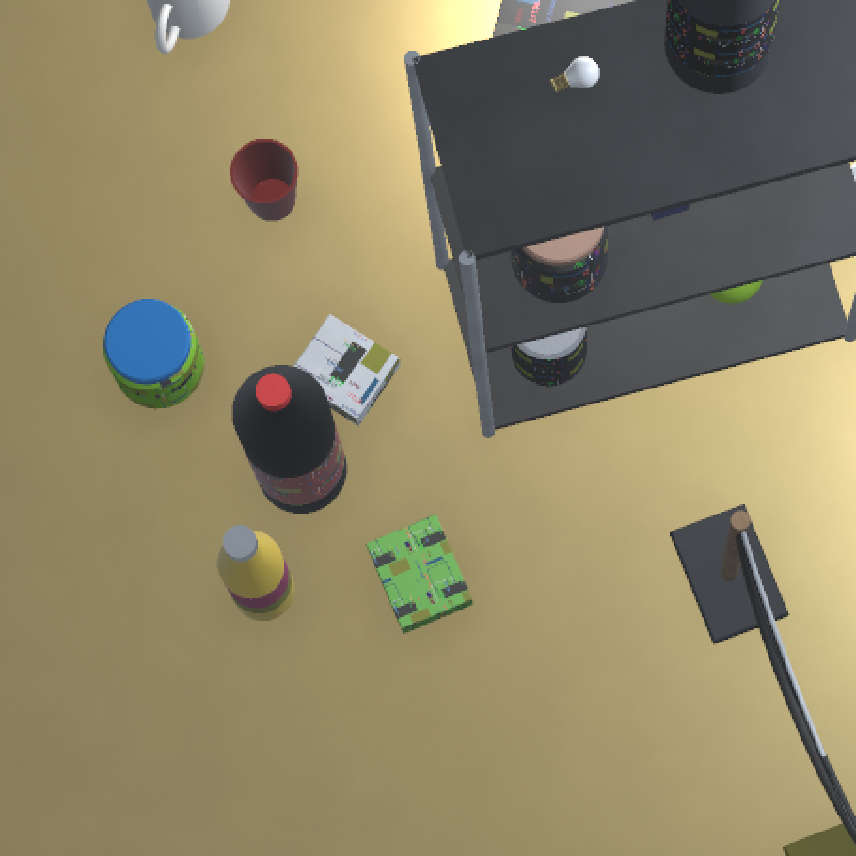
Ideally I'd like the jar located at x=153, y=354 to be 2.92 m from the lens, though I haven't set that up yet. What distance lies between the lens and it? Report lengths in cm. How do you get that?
True size ≈ 8.5 cm
Opposite edges: (112, 374), (193, 333)
Size in the image = √((193 - 112)² + (374 - 333)²) = 91 px
Focal length ≈ 3270 px
Depth = focal length · true size / size in the image = 3270 · 8.5 / 91 = 305.4 cm
